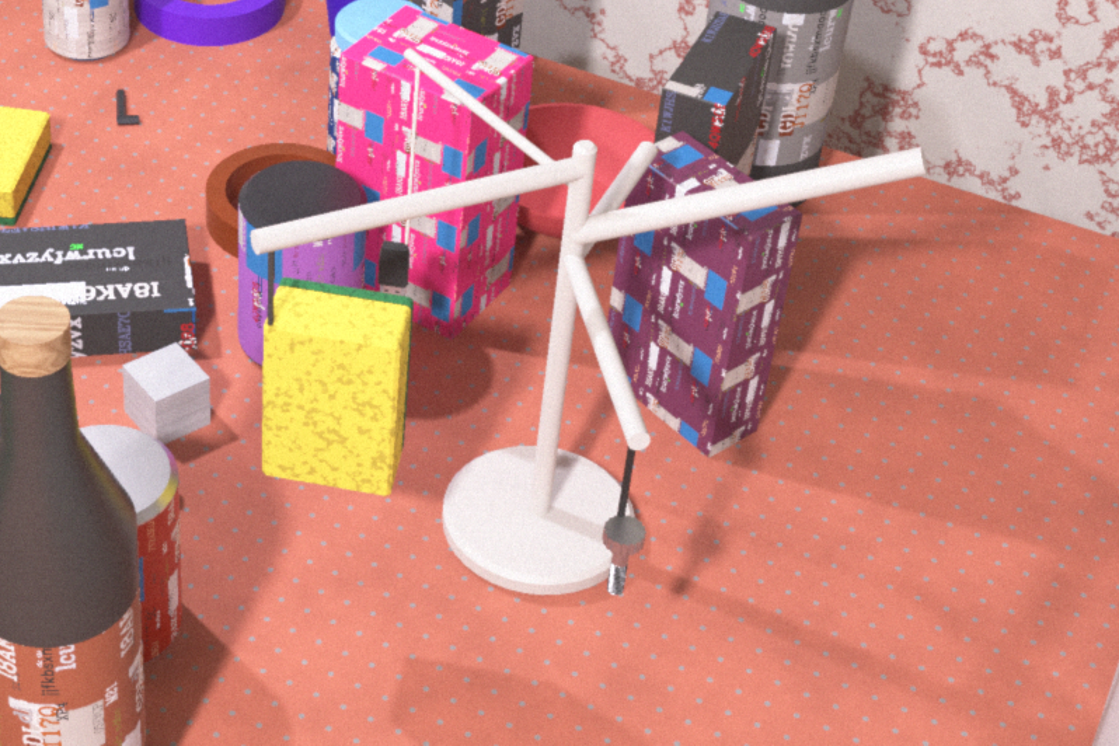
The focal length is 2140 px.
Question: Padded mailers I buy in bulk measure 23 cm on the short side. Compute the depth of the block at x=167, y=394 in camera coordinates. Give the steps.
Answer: Real size: about 5.3 cm
Opposite edges: (127, 411), (208, 377)
Apparent size = sqrt((208 - 127)^2 + (411 - 377)^2) = 88 px
Distance = focal length * real size / apparent size = 2140 * 5.3 / 88 = 128.9 cm
